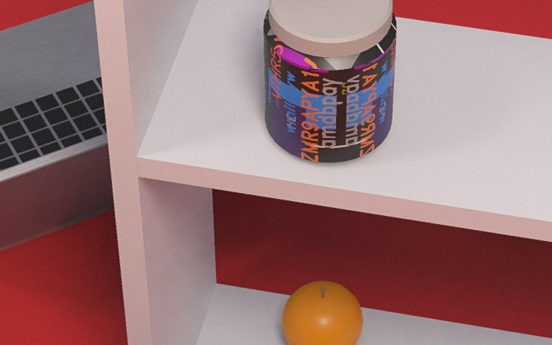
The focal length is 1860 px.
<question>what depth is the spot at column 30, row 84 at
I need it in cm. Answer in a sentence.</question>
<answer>The depth of the spot at column 30, row 84 is 163.3 centimeters.</answer>
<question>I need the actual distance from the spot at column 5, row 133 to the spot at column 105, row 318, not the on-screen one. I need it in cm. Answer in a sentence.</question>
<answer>The Euclidean distance from the spot at column 5, row 133 to the spot at column 105, row 318 measures 21.7 centimeters.</answer>
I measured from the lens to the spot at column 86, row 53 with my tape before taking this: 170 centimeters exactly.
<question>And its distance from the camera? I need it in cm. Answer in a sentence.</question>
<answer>The camera sees the spot at column 86, row 53 at a depth of 170 centimeters.</answer>
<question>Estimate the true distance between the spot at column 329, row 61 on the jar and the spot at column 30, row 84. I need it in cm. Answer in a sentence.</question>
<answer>The straight-line distance between the spot at column 329, row 61 on the jar and the spot at column 30, row 84 is 62.9 centimeters.</answer>
